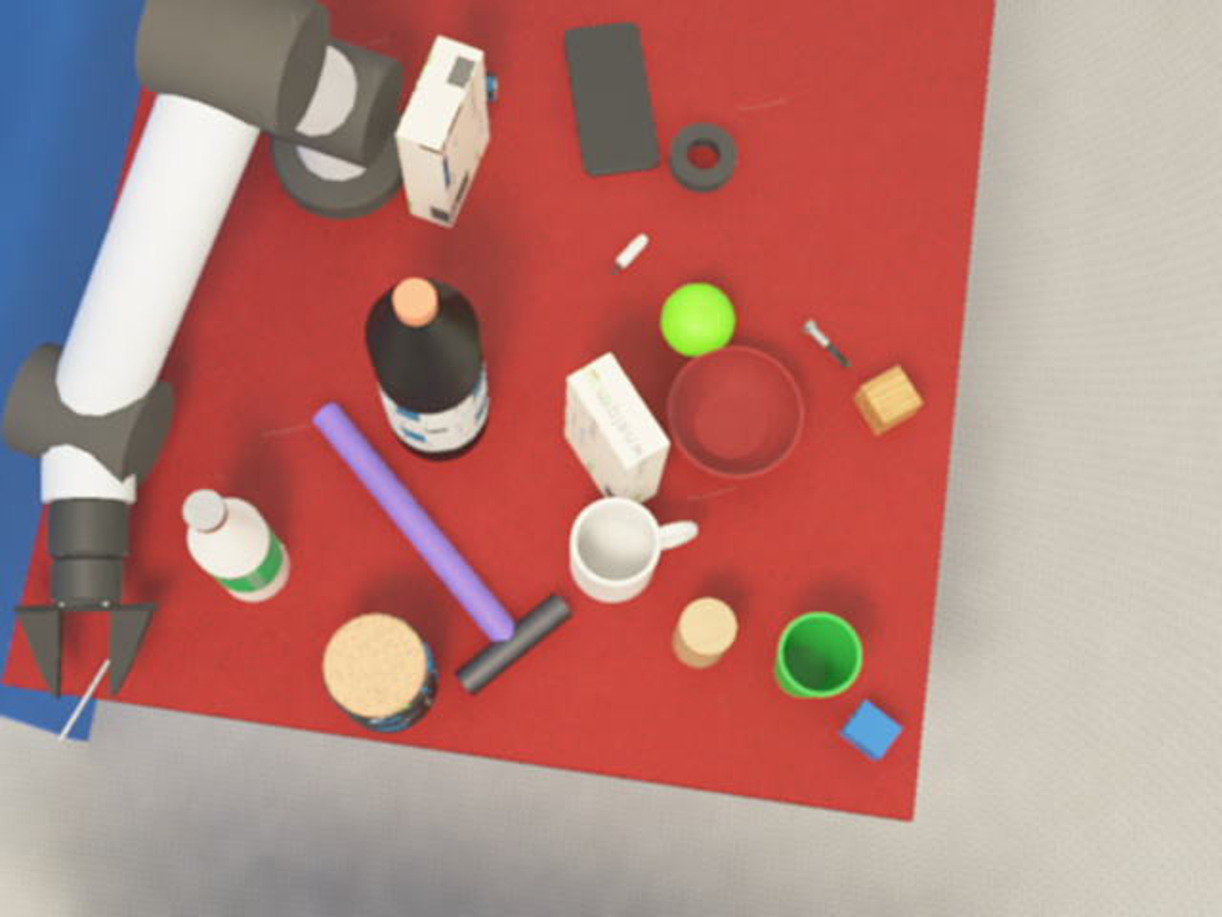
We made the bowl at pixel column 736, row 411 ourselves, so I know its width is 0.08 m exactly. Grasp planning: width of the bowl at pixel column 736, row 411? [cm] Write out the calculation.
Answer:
Real size = 8.0 cm (given)
Answer: 8.0 cm
